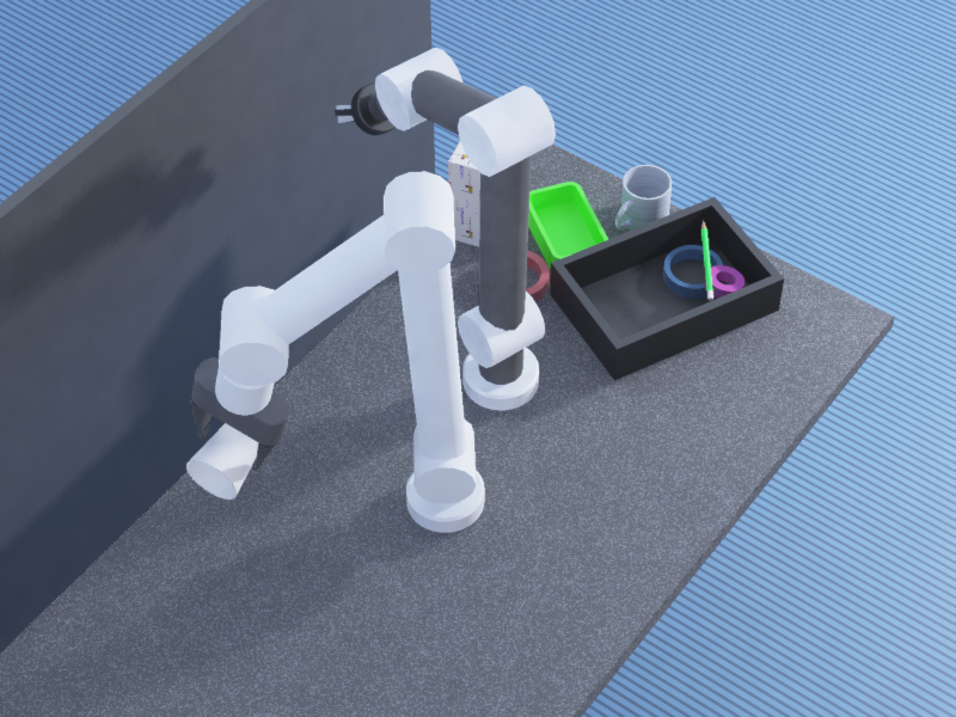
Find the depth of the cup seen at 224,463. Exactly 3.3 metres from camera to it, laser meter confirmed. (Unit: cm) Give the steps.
Depth ≈ 330.0 cm, as given
There's nothing to calculate: the depth is 330.0 cm.
